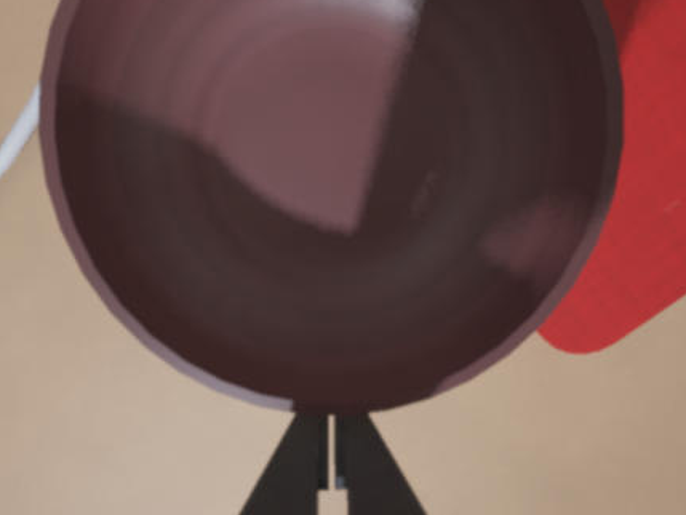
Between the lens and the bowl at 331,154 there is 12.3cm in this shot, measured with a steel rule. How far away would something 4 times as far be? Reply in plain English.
That comes to 49.2cm.

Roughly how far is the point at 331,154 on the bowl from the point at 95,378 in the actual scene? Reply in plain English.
Straight-line distance, the point at 331,154 on the bowl to the point at 95,378: 11.2cm.

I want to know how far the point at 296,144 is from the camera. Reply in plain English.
The z-distance from the camera to the point at 296,144 is 12.2cm.

